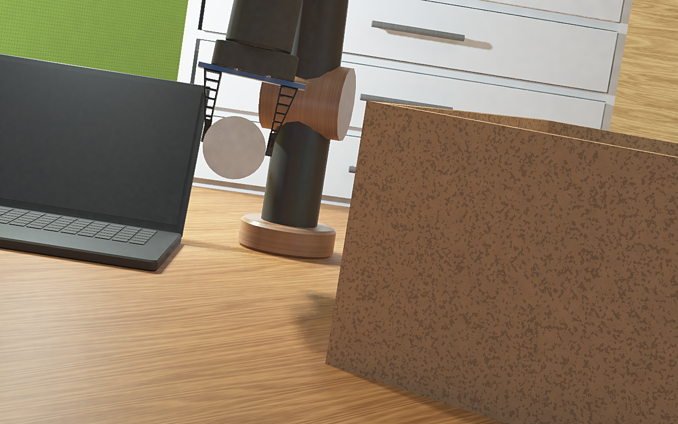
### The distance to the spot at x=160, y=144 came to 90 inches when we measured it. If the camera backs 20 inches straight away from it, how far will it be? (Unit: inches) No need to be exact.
110 inches.

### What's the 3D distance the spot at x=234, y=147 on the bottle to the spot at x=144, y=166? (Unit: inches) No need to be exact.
21 inches.

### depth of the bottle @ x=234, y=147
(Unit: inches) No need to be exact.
70 inches.

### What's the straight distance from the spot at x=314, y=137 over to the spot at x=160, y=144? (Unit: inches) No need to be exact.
10 inches.

